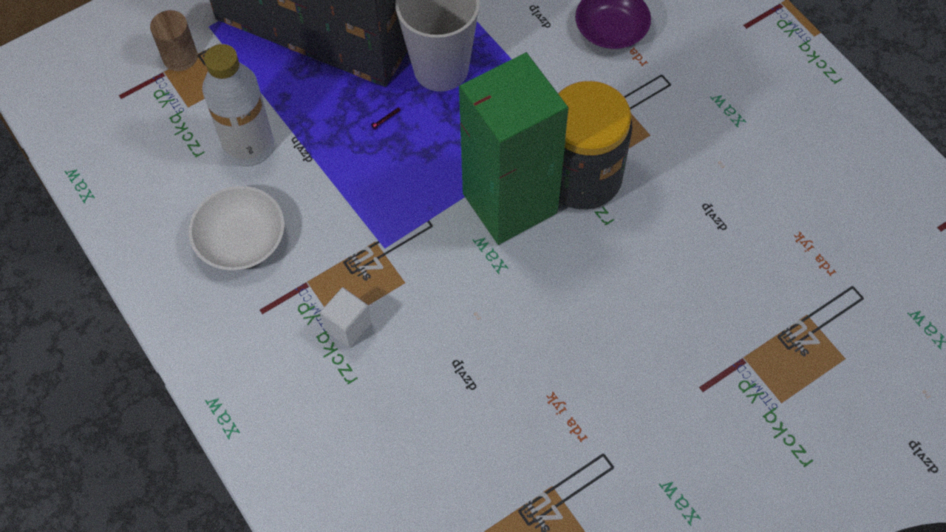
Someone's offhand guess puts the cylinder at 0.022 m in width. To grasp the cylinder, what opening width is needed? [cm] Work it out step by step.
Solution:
Distance from the camera ≈ 127.5 cm
Edges: (157, 46), (191, 34)
Size in pixels = √((191 - 157)² + (46 - 34)²) = 36 px
Focal length ≈ 1240 px
Physical size = distance from the camera · size in pixels / focal length = 127.5 · 36 / 1240 = 3.7 cm
